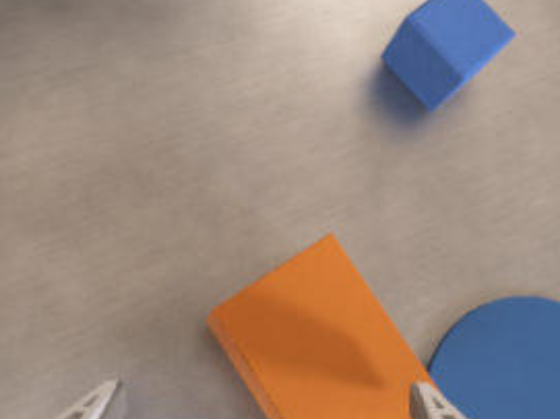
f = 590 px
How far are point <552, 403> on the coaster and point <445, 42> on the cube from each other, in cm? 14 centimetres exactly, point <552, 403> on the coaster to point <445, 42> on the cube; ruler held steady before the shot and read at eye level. 14 centimetres.
